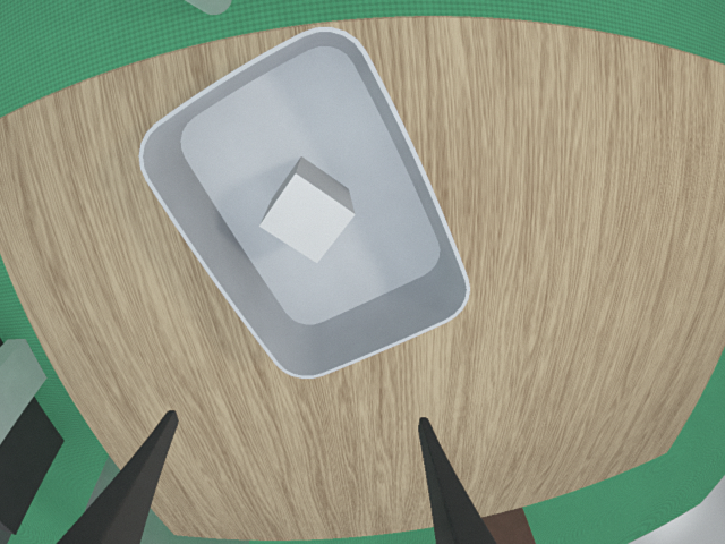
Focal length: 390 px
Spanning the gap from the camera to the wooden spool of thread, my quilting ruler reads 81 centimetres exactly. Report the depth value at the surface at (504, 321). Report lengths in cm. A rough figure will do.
42

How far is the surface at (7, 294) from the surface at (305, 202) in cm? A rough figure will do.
161

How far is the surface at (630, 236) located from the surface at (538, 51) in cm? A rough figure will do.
24

